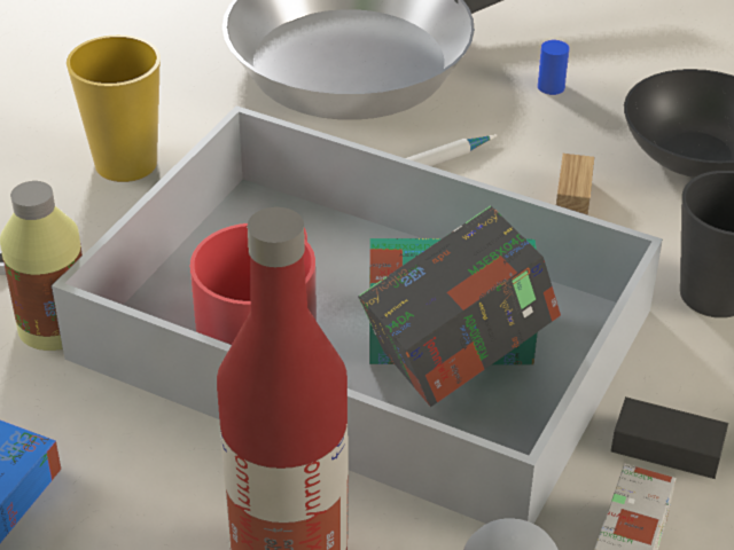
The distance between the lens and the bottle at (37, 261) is 109.4 cm.
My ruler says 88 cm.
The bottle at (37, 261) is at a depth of 88 cm.
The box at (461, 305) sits 81.3 cm from the camera.
